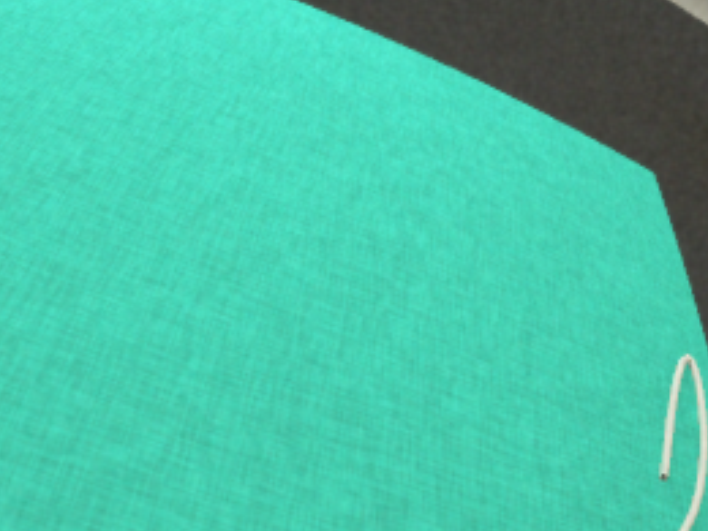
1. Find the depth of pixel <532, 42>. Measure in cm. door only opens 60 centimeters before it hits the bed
about 258.4 centimeters
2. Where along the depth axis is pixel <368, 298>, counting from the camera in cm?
about 33.6 centimeters
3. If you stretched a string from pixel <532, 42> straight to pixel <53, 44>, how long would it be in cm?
about 241.1 centimeters
